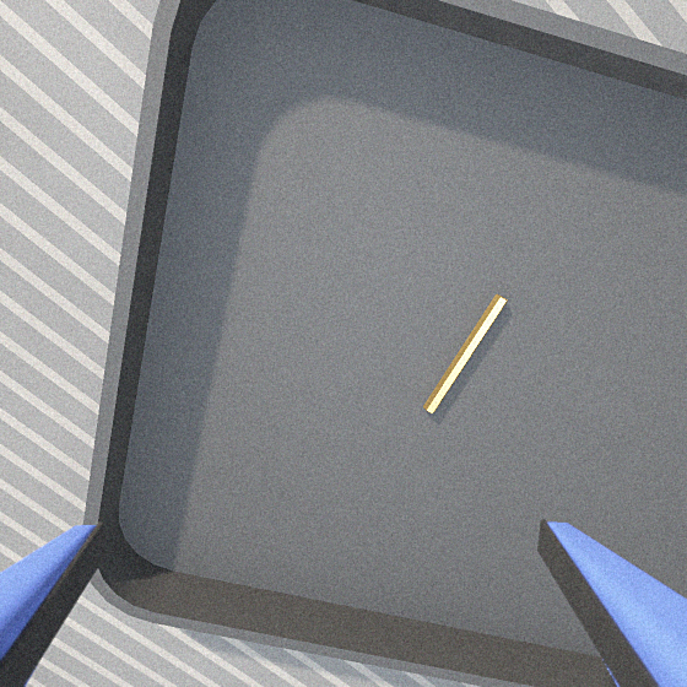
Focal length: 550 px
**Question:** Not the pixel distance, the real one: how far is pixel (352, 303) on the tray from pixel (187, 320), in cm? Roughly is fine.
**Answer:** 5

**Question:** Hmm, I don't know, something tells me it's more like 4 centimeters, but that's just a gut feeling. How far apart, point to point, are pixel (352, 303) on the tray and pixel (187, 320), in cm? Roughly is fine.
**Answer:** 5

